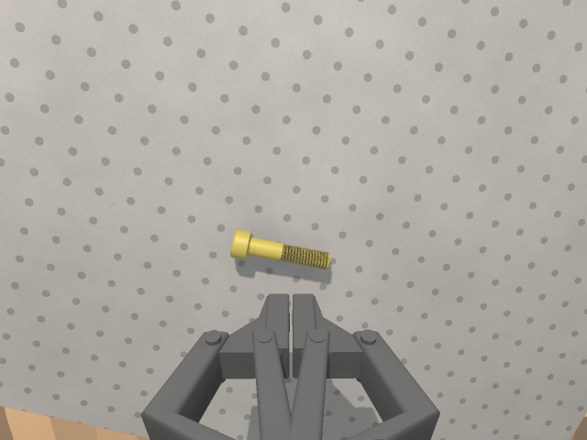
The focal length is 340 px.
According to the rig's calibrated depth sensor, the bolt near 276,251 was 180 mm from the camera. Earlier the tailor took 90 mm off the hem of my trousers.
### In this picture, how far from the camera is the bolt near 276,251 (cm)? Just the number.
18

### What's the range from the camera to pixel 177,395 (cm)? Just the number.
10.7

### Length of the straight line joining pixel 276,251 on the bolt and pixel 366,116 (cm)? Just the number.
8.5

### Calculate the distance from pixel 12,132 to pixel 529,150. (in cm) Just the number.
27.2

